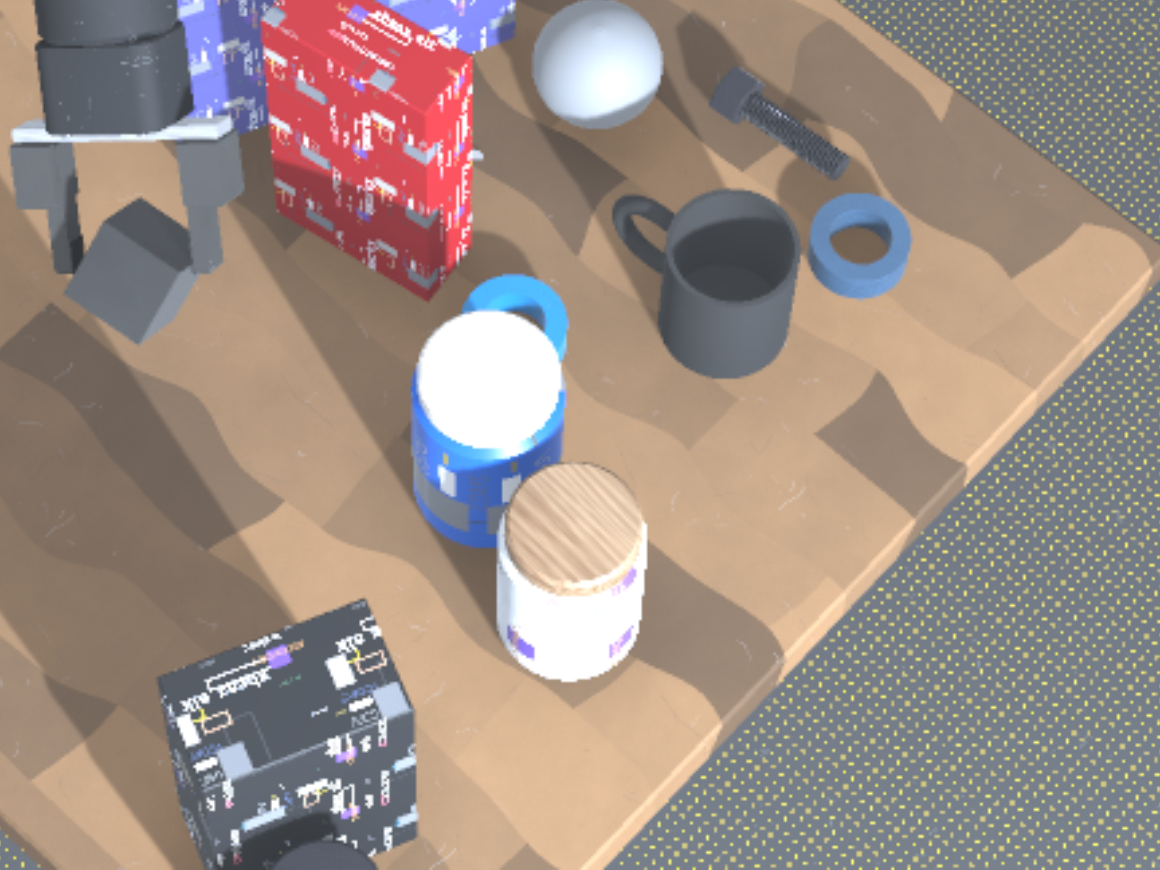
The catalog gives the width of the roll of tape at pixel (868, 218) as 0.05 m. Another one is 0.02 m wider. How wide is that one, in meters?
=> 0.07 m
